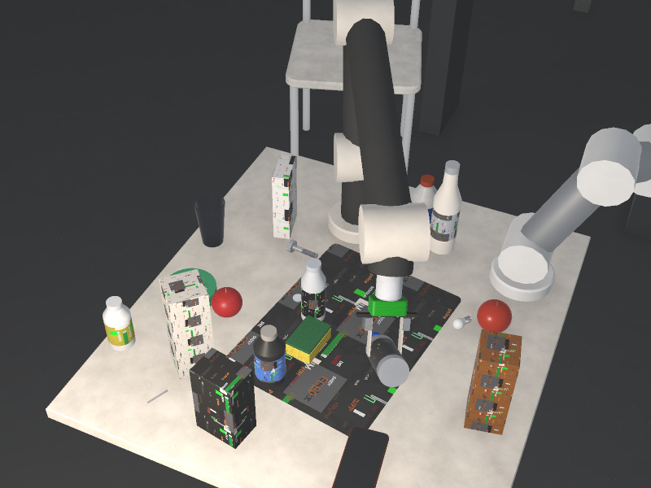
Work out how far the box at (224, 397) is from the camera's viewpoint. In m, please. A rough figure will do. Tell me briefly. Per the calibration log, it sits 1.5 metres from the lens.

The camera sees the box at (224, 397) at a depth of 1.5 metres.

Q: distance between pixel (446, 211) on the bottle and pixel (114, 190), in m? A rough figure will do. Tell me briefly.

Going straight from pixel (446, 211) on the bottle to pixel (114, 190) covers 1.6 metres.

